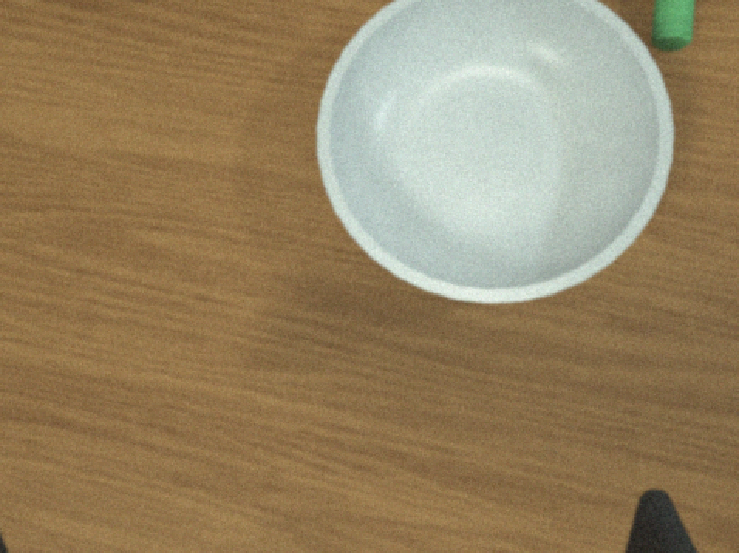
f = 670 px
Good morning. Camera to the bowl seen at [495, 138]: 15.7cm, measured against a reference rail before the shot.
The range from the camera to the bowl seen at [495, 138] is 15.7cm.
